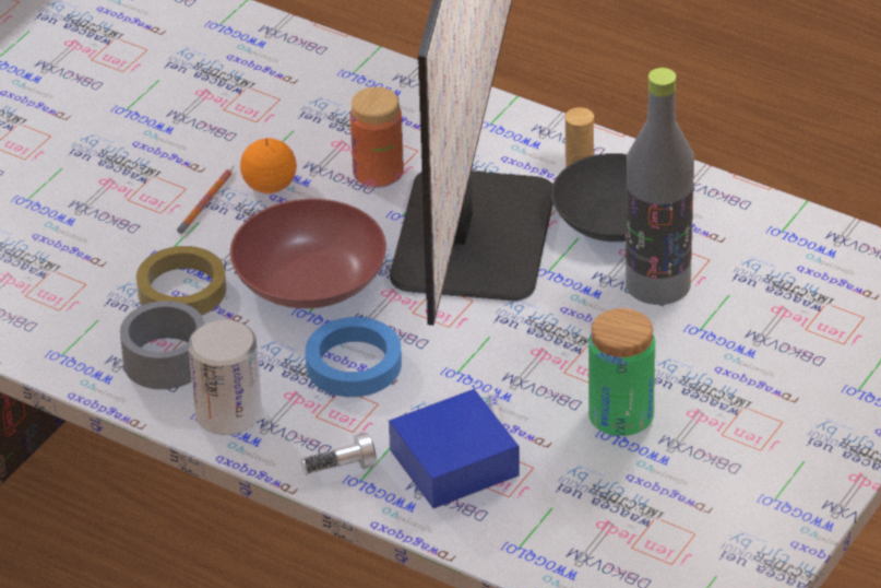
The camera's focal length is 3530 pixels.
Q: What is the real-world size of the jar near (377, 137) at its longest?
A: around 0.12 m
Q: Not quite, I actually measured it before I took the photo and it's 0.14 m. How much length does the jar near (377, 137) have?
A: 0.14 m
